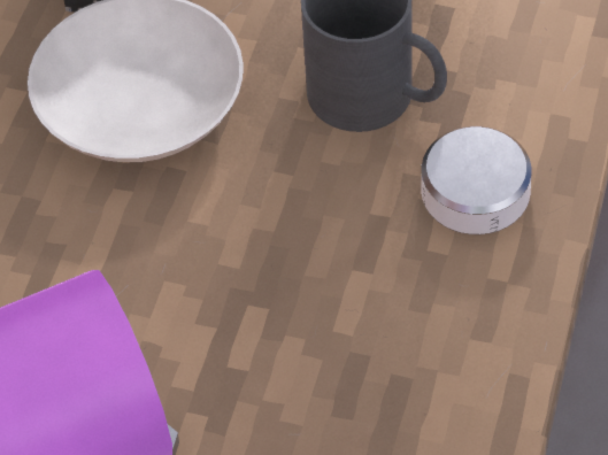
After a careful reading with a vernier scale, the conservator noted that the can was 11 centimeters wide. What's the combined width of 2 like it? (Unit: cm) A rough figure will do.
That would be 22 centimeters.
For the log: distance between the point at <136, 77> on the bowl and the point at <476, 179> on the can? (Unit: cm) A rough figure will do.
It comes to 40 centimeters.
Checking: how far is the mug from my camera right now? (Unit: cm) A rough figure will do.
That's 208 centimeters.
